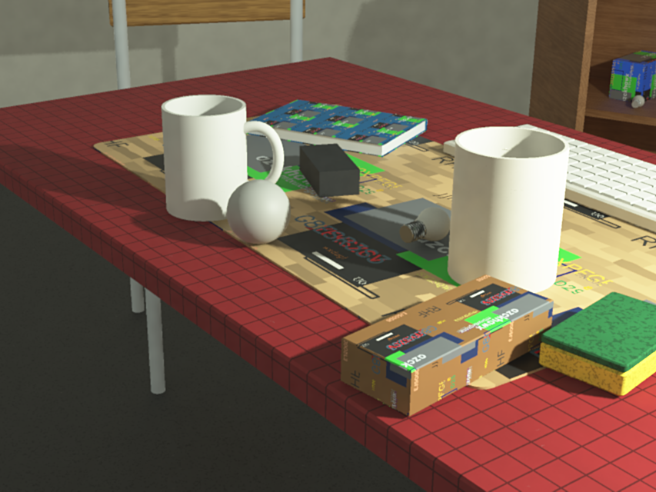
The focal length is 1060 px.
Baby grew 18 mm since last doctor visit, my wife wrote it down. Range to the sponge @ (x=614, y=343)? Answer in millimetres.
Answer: 717
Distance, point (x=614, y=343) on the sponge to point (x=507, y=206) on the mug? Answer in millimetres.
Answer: 148
